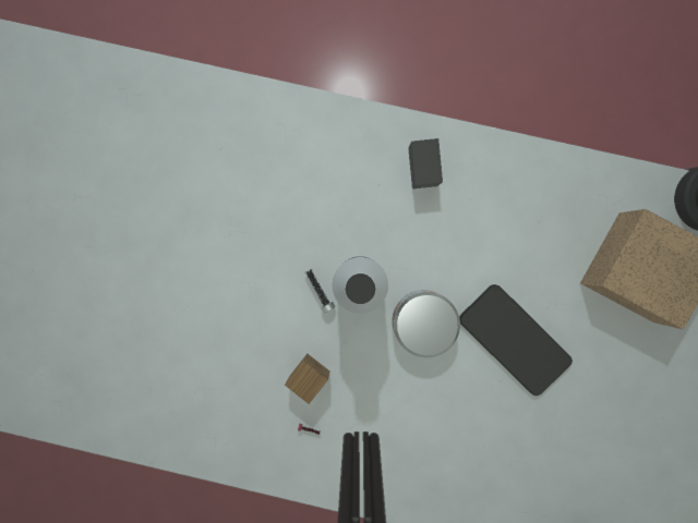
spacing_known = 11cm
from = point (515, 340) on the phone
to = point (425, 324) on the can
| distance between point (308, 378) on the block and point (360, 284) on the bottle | 15.5cm. |
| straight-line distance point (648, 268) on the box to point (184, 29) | 119.6cm. |
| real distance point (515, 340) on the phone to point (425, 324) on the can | 11cm. |
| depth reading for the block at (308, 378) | 44.1cm. |
